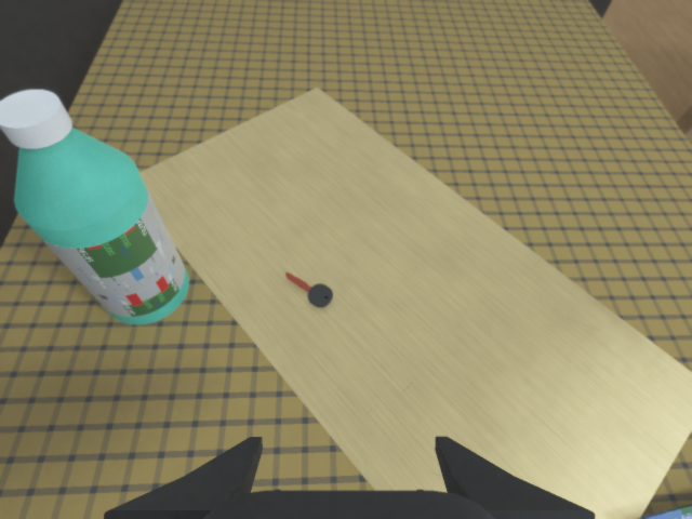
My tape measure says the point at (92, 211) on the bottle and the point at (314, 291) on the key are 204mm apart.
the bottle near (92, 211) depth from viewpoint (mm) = 273
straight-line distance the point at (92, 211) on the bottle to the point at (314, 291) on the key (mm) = 204
